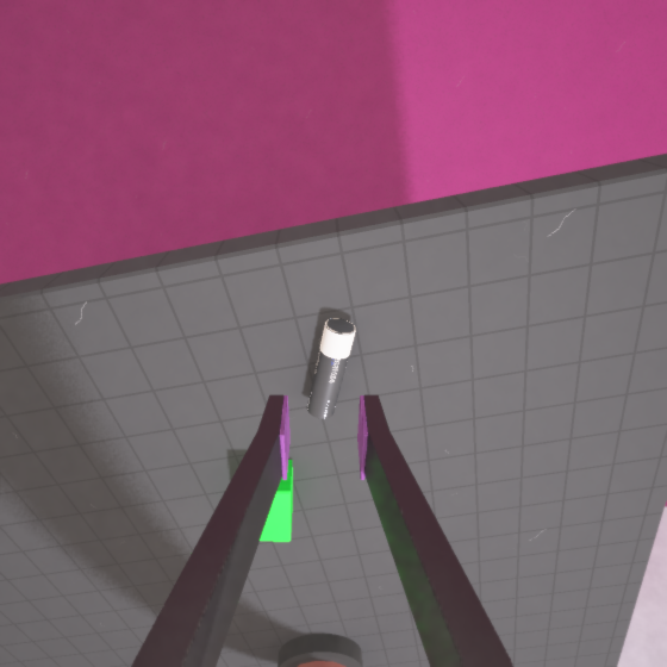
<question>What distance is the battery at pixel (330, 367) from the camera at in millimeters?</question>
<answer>266 mm</answer>
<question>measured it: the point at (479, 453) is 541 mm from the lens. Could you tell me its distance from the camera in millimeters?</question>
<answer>541 mm</answer>
